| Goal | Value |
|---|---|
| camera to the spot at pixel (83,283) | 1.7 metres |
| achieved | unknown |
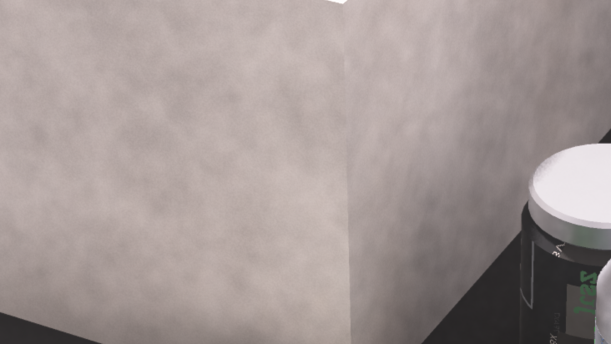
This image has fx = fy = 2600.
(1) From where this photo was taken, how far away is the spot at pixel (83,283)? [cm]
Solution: It's about 125.9cm away.
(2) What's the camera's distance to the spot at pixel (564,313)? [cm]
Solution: Somewhere near 118.1cm.
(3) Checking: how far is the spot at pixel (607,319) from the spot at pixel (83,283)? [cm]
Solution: The distance is about 29.5cm.
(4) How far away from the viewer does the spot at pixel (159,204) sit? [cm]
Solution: Roughly 120.9cm from the viewpoint.
